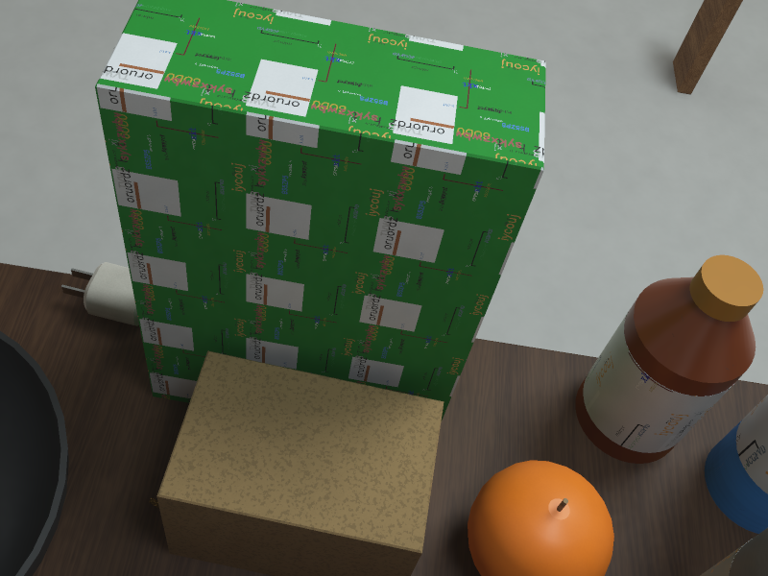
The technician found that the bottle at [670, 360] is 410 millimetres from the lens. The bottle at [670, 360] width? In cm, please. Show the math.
Distance from the camera: about 41.0 cm, as given
Edges: (627, 313), (719, 399)
Size in the image = sqrt((719 - 627)^2 + (399 - 313)^2) = 126 px
Focal length: about 850 px
Actual size = distance from the camera * size in the image / focal length = 41.0 * 126 / 850 = 6.1 cm
